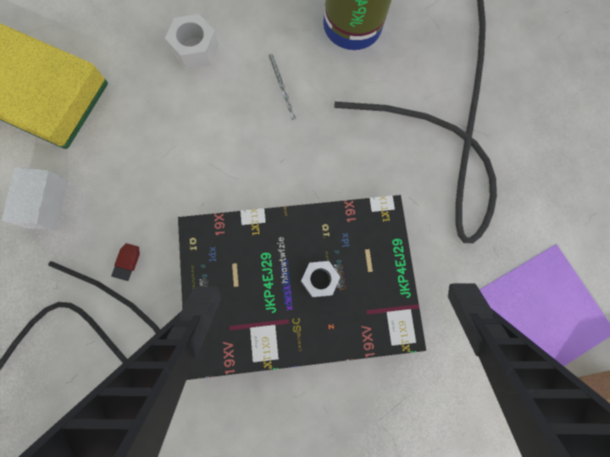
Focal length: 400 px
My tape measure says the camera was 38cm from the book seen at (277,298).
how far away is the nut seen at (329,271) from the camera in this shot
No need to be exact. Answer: 37cm
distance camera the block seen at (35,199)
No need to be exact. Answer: 38cm
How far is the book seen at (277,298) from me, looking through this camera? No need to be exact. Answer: 38cm
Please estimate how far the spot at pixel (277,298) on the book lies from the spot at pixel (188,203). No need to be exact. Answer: 14cm
